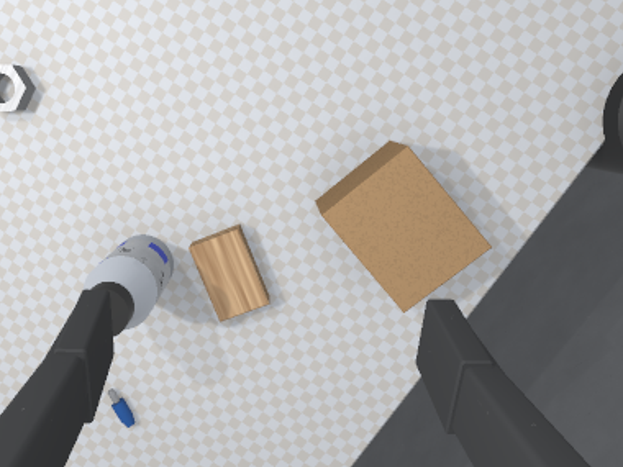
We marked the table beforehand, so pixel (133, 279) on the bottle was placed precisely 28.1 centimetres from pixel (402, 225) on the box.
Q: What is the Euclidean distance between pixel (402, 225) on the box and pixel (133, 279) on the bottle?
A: 28.1 centimetres.
